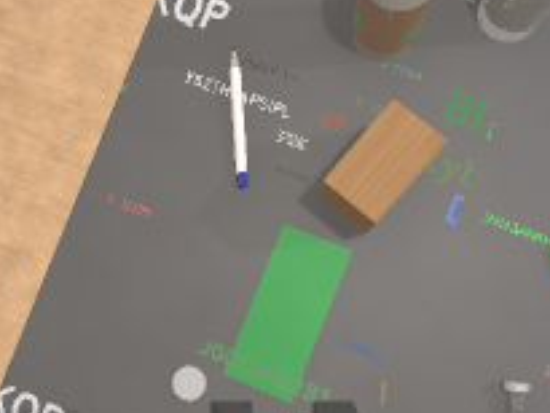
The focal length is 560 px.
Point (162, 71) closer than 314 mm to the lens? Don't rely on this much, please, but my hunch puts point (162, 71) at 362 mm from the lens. no
